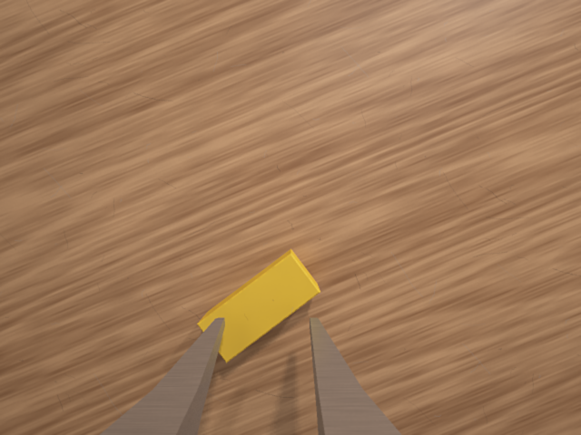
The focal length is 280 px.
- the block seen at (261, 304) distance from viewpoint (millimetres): 136
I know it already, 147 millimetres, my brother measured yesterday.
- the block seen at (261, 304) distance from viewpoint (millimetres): 147
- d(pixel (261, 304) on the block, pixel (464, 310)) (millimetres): 124
